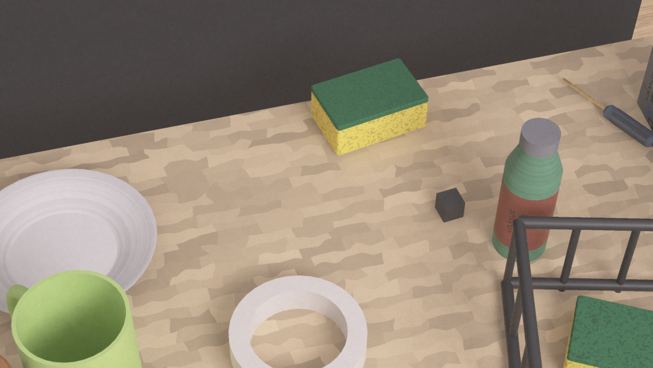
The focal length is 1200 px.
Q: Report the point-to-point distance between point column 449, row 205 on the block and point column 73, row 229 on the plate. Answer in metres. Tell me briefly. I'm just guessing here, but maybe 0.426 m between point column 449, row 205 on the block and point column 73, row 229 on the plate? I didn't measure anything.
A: Somewhere around 0.316 m.
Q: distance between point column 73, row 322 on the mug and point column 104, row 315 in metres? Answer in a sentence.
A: It comes to 0.026 m.
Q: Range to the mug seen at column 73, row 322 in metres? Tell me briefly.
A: Roughly 0.875 m.
